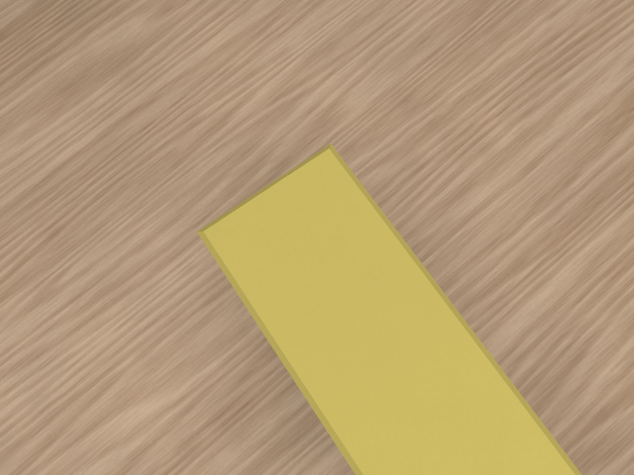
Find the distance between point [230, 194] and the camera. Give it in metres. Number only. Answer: 0.202
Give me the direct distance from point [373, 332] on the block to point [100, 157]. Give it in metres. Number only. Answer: 0.11
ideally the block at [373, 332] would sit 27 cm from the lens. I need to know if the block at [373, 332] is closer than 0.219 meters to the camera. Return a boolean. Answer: True
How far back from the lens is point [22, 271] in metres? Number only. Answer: 0.2
